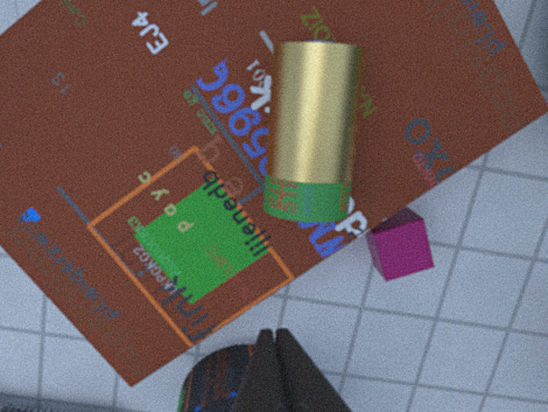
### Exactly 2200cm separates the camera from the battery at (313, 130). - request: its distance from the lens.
I think there's been a mix-up: it looks like 16.9cm, not 2200cm.

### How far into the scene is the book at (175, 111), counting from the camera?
19.5cm.

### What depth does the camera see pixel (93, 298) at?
21.2cm.

